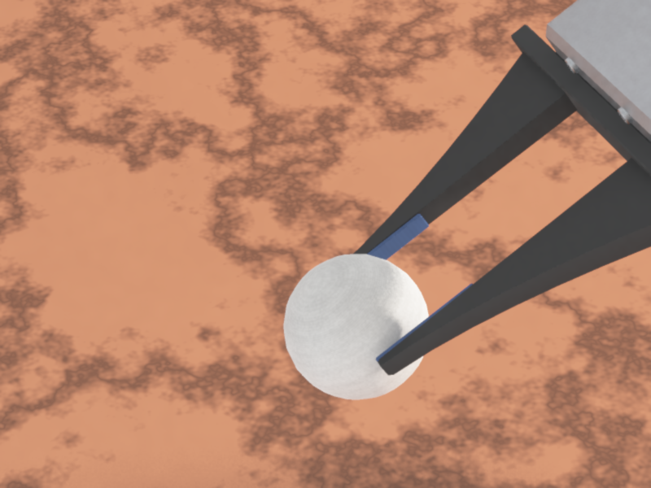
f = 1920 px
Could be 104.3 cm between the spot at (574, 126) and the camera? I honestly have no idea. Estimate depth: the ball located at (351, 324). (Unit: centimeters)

50.4 cm

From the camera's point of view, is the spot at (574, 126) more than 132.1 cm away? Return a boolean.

False

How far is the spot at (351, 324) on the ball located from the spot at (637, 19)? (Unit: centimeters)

11.3 cm

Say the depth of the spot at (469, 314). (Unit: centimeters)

49.7 cm

